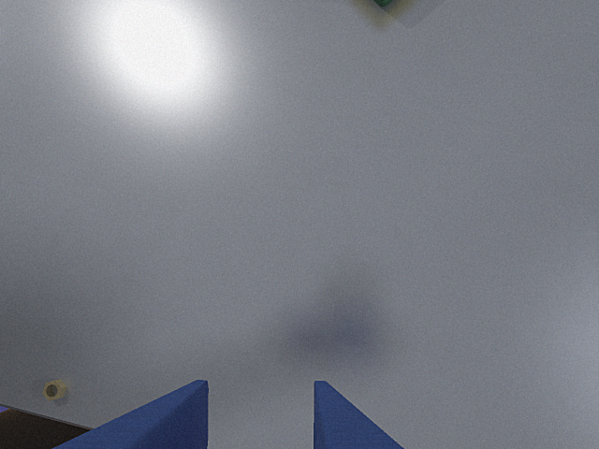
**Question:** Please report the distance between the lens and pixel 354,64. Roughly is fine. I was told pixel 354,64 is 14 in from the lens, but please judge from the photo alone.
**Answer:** 11 in

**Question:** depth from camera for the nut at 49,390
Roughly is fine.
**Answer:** 10 in

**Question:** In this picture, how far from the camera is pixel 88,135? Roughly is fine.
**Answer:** 11 in

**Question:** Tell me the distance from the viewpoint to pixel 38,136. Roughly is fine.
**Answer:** 11 in

